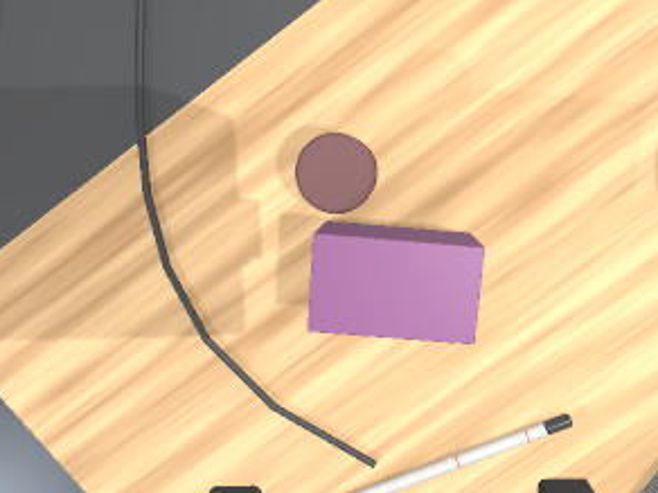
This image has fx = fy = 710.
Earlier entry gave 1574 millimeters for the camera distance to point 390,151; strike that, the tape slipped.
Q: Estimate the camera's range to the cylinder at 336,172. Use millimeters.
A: 294 millimeters
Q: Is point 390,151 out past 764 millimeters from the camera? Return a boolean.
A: False
